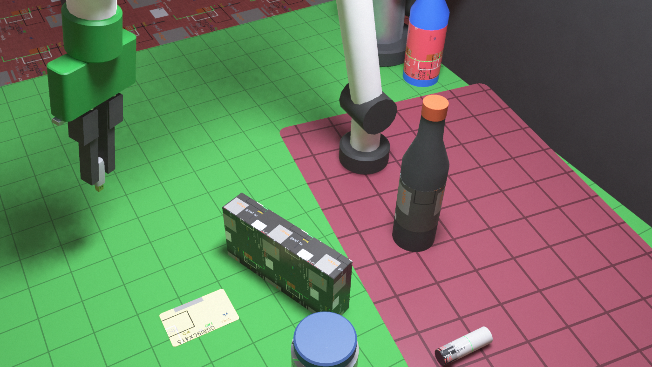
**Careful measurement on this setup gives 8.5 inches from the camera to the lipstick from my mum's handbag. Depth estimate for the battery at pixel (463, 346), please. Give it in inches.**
29.8 inches

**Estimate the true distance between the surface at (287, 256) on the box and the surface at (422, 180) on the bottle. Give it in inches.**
7.5 inches

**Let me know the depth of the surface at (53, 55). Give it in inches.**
93.9 inches

